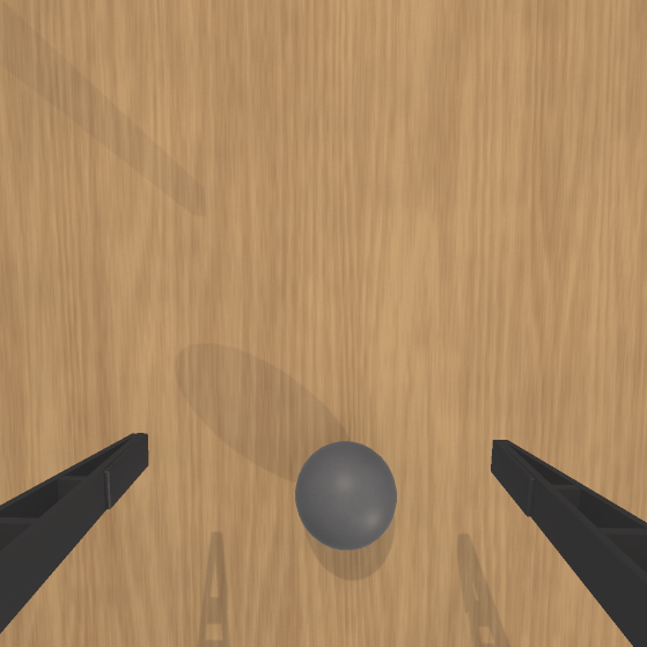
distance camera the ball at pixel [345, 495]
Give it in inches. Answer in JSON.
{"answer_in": 6.4}
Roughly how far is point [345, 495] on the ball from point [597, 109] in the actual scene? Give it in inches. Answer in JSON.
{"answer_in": 7.6}
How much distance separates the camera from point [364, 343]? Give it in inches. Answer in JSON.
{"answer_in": 7.8}
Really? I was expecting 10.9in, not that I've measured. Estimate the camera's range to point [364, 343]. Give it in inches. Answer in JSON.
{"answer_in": 7.8}
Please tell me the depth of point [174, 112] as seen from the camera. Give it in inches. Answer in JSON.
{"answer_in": 7.5}
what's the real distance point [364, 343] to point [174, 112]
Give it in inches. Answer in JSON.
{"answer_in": 5.2}
